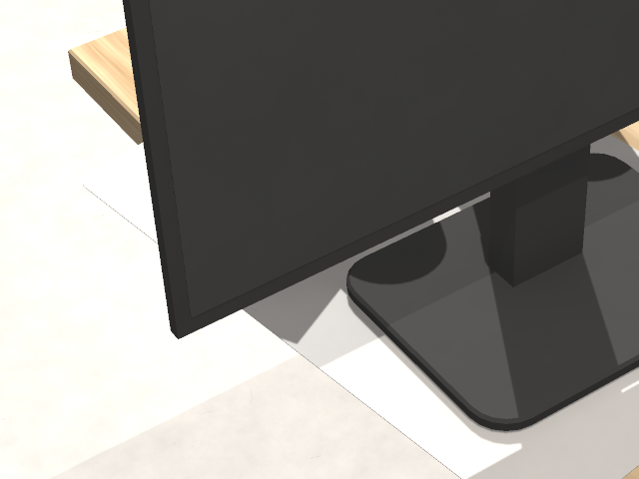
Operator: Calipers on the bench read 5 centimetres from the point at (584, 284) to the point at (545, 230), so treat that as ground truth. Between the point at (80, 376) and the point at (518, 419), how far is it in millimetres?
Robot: 1603 mm
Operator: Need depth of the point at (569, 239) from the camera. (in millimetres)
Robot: The depth is 1181 mm.
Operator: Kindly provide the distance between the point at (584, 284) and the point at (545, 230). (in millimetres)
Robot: 50 mm
